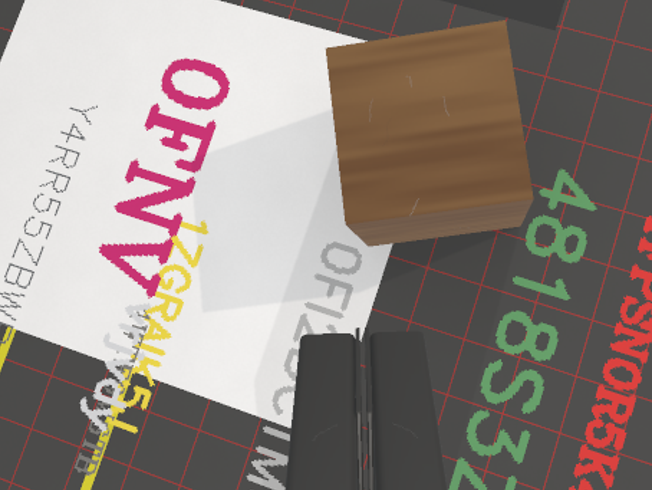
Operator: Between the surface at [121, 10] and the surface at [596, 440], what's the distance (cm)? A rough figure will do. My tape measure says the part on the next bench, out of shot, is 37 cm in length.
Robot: 20 cm
